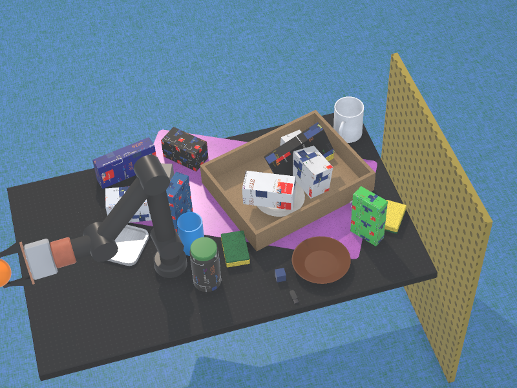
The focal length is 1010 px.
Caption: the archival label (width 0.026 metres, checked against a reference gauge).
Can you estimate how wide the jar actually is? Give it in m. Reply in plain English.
For the jar, the width is 0.07 metres.
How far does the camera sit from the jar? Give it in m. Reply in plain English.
Seen from the camera, the jar lies at a depth of 2.61 metres.
